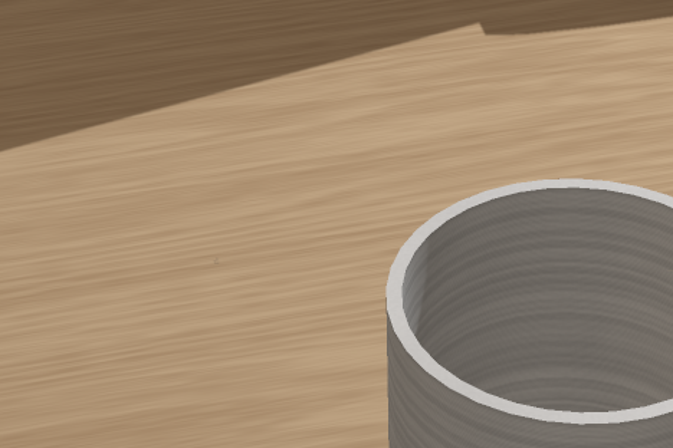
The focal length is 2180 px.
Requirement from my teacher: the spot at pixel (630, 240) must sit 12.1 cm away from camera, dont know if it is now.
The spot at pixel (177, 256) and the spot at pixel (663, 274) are 17.7 cm apart.
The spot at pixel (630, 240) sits 44.2 cm from the camera.
